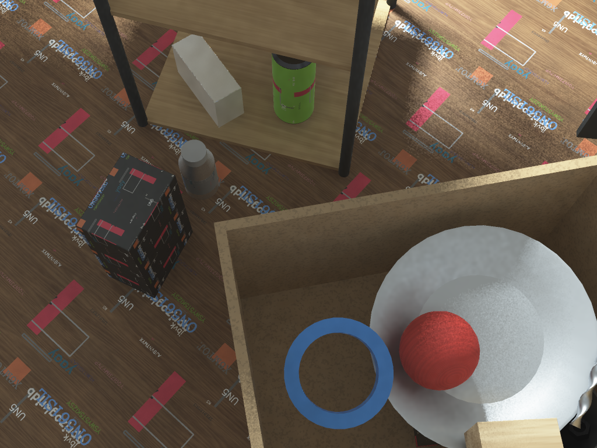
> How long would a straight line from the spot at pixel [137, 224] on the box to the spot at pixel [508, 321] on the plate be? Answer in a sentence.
The straight-line distance between the spot at pixel [137, 224] on the box and the spot at pixel [508, 321] on the plate is 0.39 m.
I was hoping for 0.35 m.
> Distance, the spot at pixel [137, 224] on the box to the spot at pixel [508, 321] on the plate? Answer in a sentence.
The spot at pixel [137, 224] on the box and the spot at pixel [508, 321] on the plate are 0.39 m apart.
